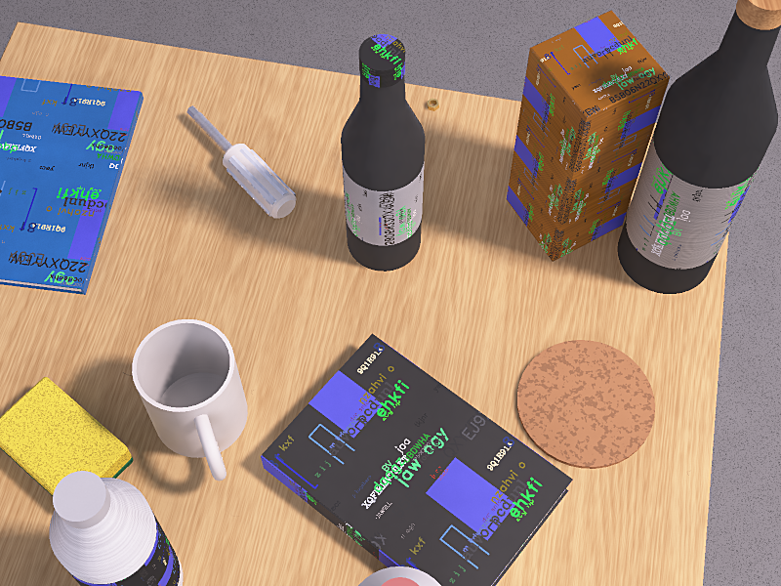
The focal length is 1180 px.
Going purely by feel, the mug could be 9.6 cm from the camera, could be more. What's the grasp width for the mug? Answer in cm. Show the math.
Distance ≈ 82.5 cm
Opposite edges: (152, 420), (240, 381)
Span in pixels = sqrt((240 - 152)^2 + (420 - 381)^2) = 96 px
Physical span = distance * span in pixels / focal length = 82.5 * 96 / 1180 = 6.7 cm
